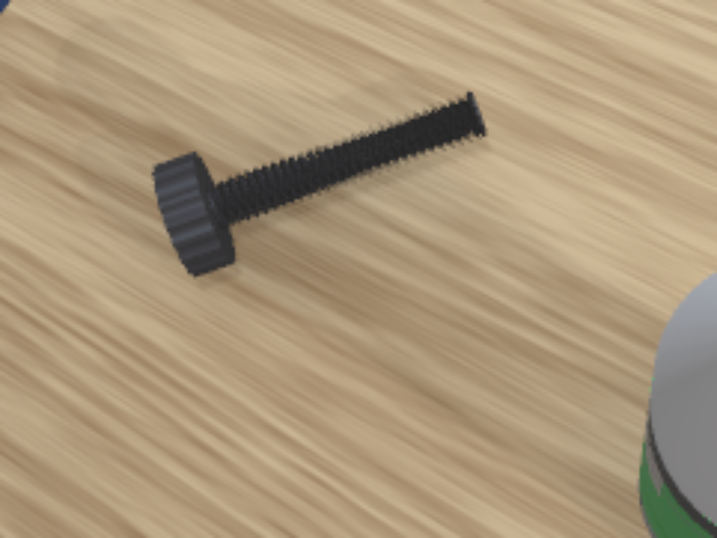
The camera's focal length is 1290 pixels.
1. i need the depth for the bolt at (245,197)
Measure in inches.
~15.9 inches
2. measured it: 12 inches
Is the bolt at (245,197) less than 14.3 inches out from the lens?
Yes
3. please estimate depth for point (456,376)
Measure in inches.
~11.8 inches
